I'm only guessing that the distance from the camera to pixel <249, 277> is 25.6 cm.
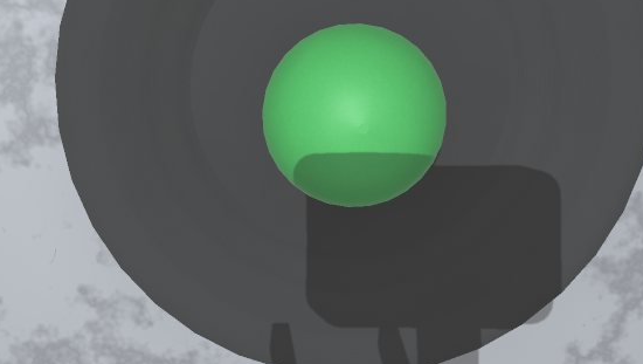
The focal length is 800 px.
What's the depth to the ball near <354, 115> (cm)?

~22 cm

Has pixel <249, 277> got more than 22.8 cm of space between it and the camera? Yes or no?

yes

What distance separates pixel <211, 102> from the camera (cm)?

~27.3 cm

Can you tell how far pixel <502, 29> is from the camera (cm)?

~27.4 cm

